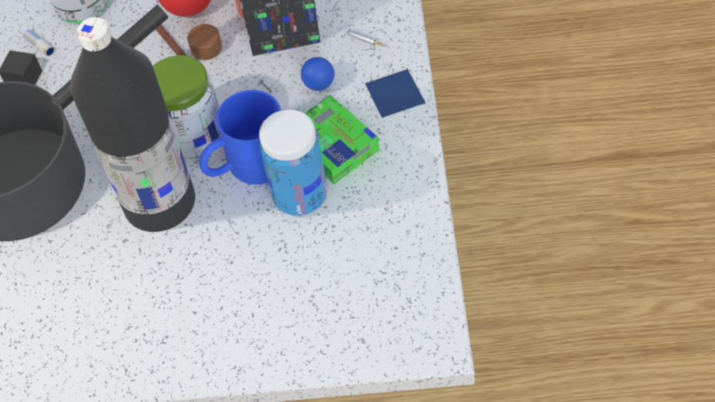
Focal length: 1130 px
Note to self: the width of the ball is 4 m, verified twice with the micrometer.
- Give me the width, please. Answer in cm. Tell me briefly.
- 4 m can't be right. It looks like about 4 cm.
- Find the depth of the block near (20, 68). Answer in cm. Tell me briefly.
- It's 145 cm away.
